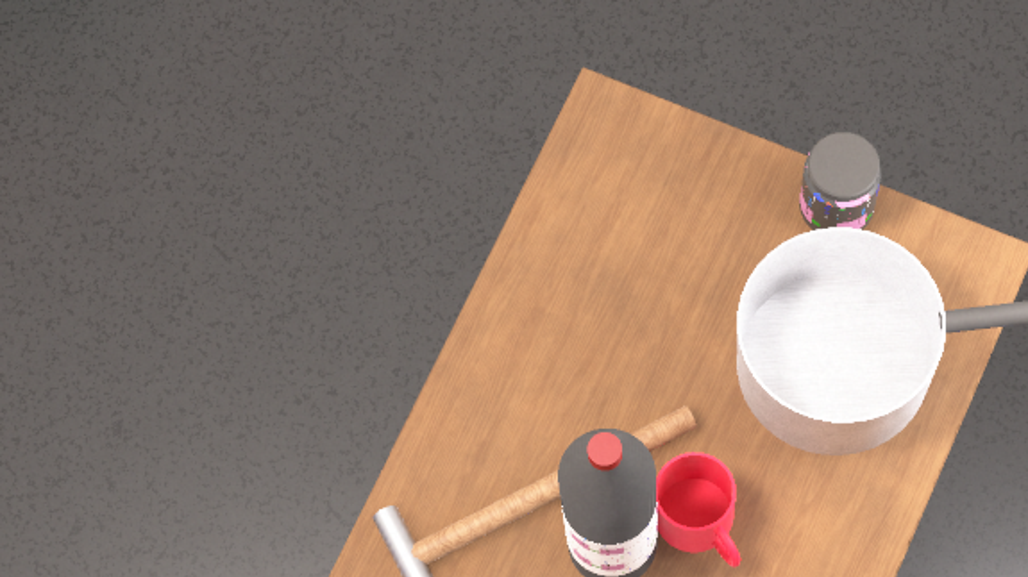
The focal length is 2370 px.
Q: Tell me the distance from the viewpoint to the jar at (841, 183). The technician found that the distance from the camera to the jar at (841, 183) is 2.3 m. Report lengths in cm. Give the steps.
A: Distance ≈ 230.0 cm (given)
No estimate is needed, so the answer is 230.0 cm.
